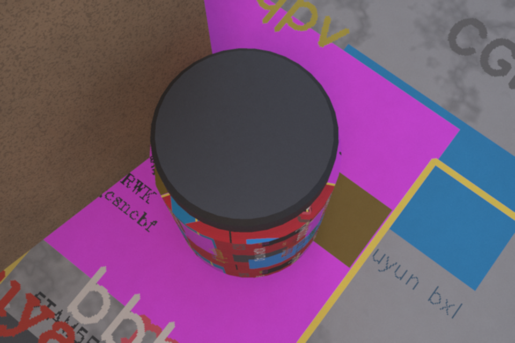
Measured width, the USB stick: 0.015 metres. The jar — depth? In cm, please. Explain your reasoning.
Actual size ≈ 7.1 cm
Edges: (151, 162), (340, 162)
Size in pixels = 340 - 151 = 189 px
Focal length ≈ 700 px
Depth = focal length · actual size / size in pixels = 700 · 7.1 / 189 = 26.3 cm
